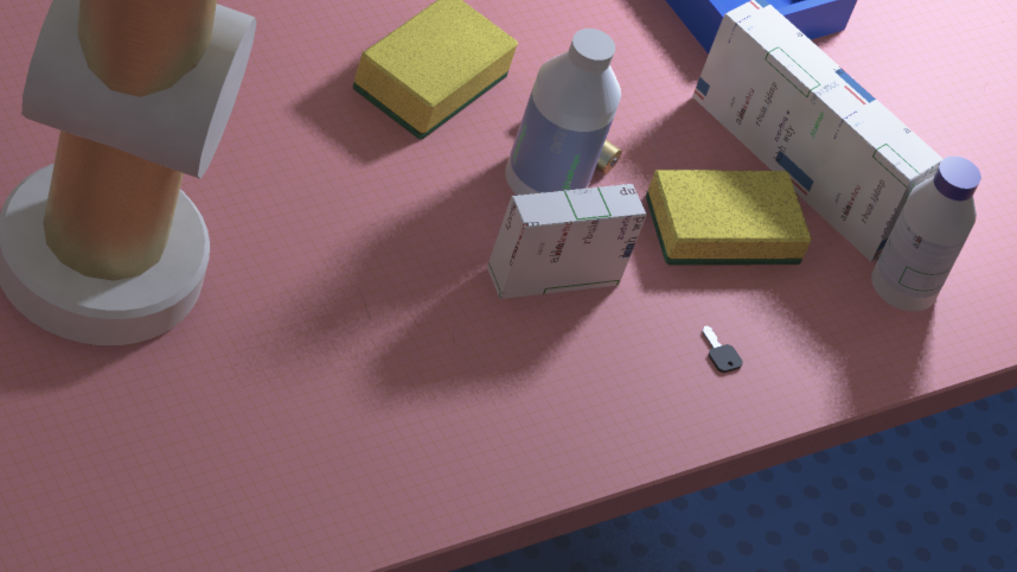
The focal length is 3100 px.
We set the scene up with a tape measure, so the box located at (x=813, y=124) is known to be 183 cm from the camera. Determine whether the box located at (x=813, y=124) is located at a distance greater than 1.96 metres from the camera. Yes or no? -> no
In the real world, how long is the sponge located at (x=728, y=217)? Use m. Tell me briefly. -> 0.09 metres.
